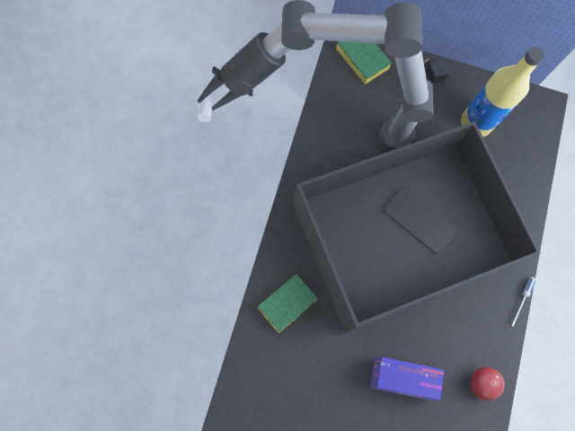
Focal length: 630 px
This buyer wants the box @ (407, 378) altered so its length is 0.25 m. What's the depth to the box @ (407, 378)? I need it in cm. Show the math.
Actual size ≈ 13.2 cm
Opposite edges: (373, 371), (441, 385)
Size in pixels = √((441 − 373)² + (385 − 371)²) = 69 px
Depth = focal length × actual size ÷ size in pixels = 630 × 13.2 ÷ 69 = 120.5 cm
